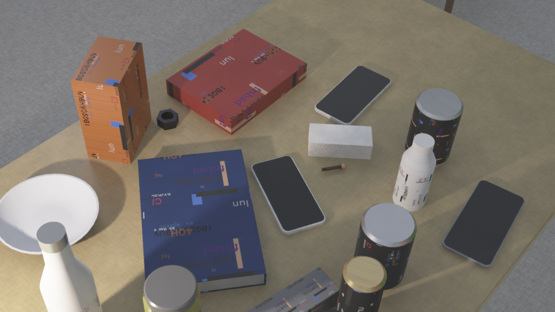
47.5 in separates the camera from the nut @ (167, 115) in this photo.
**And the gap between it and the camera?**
The depth is 47.5 in.

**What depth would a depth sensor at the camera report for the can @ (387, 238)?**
That's 36 in.

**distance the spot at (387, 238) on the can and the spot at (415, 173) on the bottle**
6 in

